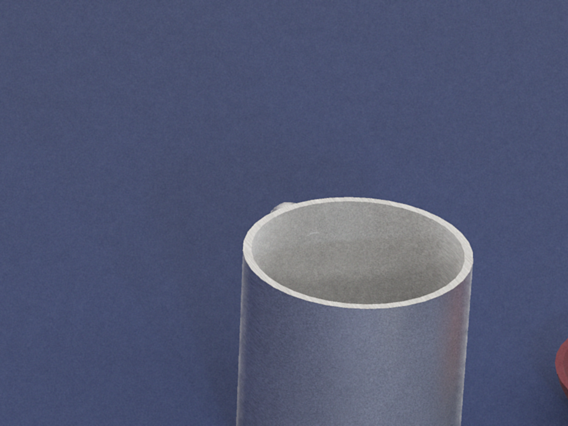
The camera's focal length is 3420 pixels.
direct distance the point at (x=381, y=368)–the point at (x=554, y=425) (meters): 0.11
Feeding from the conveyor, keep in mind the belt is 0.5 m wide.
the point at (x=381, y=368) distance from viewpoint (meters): 1.21
